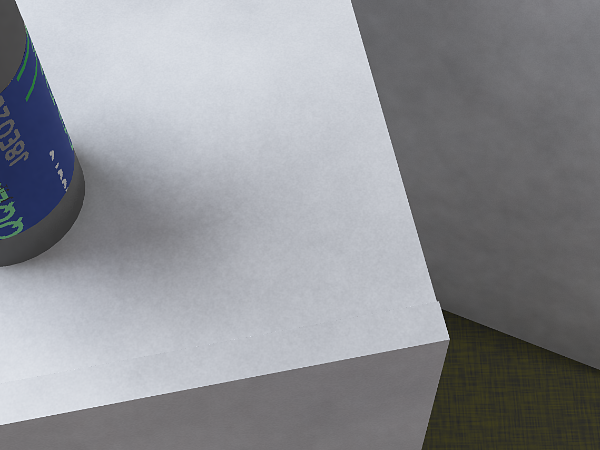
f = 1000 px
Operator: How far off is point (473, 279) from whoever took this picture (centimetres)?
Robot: Looks like 87.2 centimetres.
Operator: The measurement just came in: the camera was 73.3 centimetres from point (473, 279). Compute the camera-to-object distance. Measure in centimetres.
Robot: 73.3 centimetres from the camera.
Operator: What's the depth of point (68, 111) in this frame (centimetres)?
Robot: It's 27.1 centimetres away.
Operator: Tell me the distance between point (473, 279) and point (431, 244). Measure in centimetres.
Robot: 4.5 centimetres
